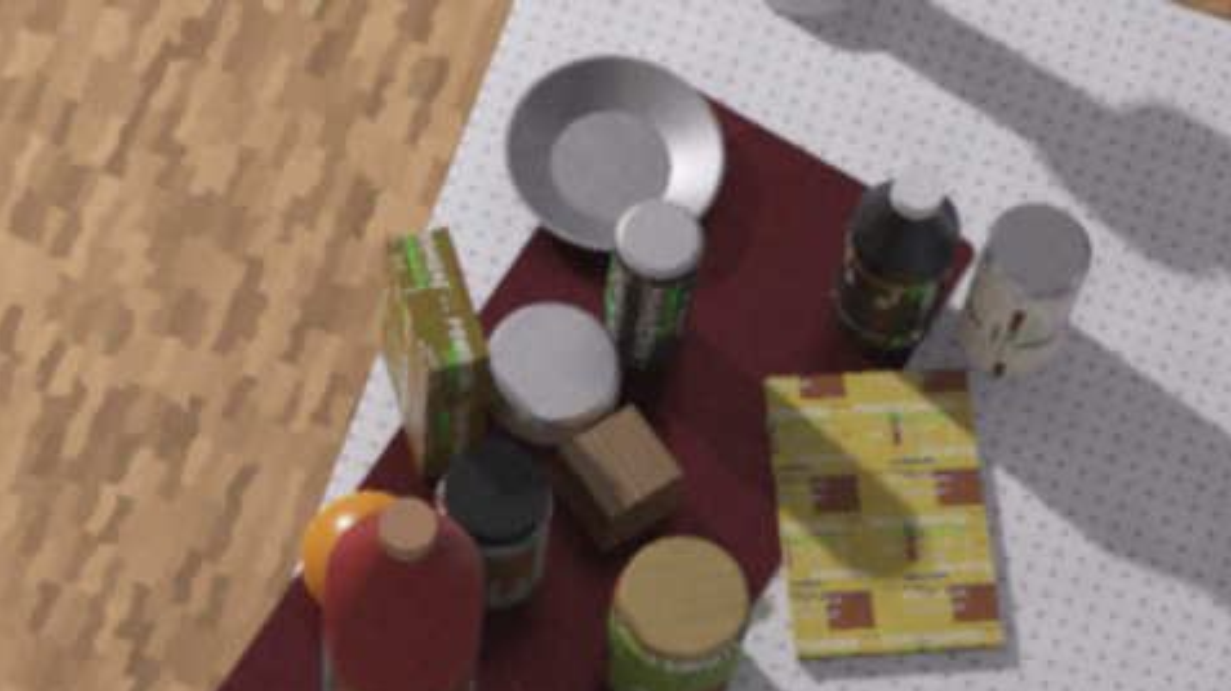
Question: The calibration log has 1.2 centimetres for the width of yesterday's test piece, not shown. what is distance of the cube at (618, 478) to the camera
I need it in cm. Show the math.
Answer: Actual size ≈ 6.7 cm
Edges: (572, 508), (662, 448)
Size in the image = √((662 - 572)² + (508 - 448)²) = 108 px
Focal length ≈ 3880 px
Distance = focal length · actual size / size in the image = 3880 · 6.7 / 108 = 240.7 cm
